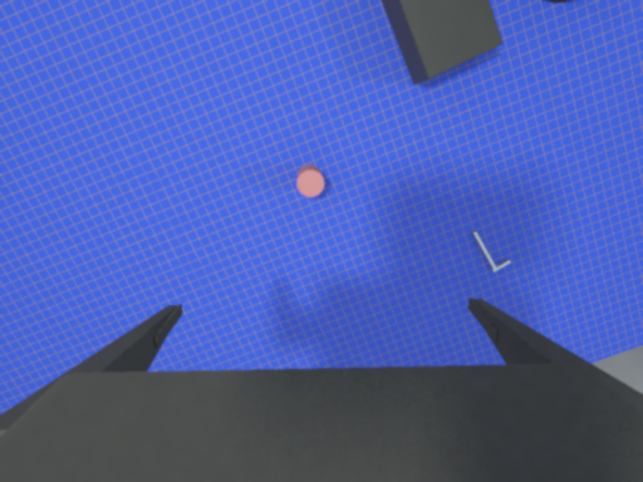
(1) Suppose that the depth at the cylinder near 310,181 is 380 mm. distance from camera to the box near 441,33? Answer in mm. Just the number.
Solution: 348
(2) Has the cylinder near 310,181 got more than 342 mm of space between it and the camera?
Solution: yes
